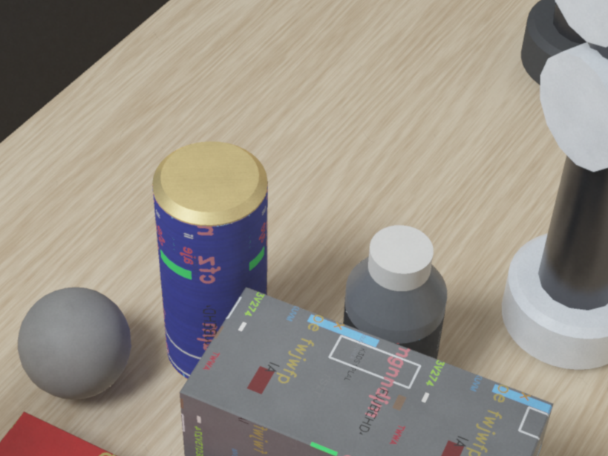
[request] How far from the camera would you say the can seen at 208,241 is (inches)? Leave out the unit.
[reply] 23.9
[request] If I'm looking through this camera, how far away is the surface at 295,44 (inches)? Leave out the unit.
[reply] 34.6
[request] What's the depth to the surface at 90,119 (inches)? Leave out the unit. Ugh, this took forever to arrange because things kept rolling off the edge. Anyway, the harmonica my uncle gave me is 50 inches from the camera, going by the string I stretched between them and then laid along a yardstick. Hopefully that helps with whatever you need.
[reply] 32.6
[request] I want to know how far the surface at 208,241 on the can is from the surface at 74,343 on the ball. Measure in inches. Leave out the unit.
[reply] 3.8
